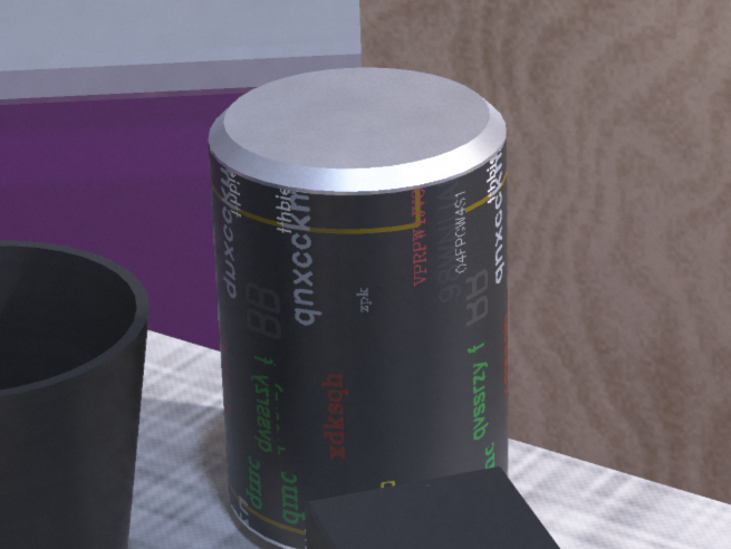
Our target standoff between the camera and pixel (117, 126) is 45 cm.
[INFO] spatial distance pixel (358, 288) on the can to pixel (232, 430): 6.5 cm
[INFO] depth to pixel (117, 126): 267.7 cm
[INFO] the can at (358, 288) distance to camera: 63.1 cm
